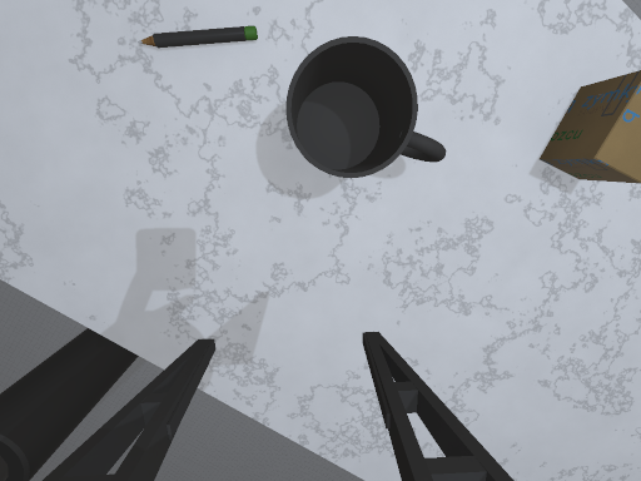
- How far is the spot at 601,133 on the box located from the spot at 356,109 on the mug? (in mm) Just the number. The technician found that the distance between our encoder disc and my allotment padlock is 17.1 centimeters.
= 179
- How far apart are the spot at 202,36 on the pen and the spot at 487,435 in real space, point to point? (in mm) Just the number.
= 474
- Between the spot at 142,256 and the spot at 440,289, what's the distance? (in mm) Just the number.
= 281
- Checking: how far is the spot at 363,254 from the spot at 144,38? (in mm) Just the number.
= 251
